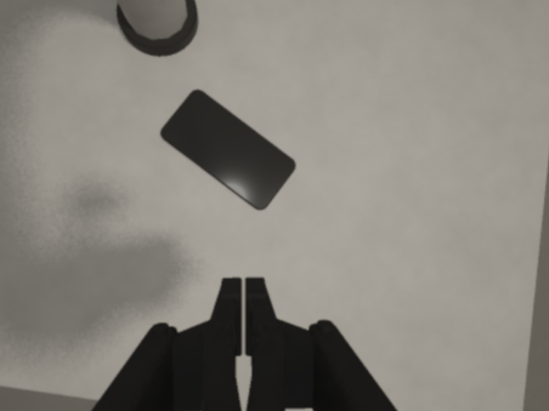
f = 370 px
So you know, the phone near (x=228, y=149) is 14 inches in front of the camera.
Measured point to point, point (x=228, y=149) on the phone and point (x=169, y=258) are 5 inches apart.
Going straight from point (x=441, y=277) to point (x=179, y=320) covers 10 inches.
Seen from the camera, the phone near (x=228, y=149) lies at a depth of 14 inches.
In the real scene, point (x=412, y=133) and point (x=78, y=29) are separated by 14 inches, point to point.
